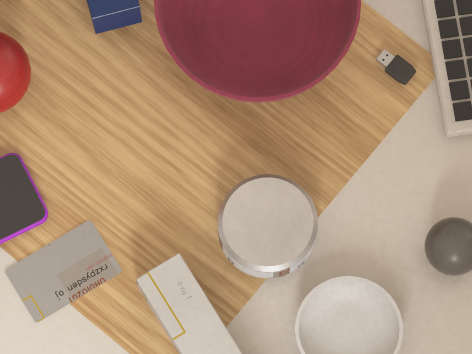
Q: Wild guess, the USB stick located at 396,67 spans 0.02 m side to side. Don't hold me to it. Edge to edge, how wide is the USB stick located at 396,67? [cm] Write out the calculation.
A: Distance ~ 173.1 cm
Endpoints: (388, 74), (402, 57)
Apparent size = sqrt((402 - 388)**2 + (74 - 57)**2) = 22 px
Focal length ~ 1980 px
Real size = distance * apparent size / focal length = 173.1 * 22 / 1980 = 1.9 cm
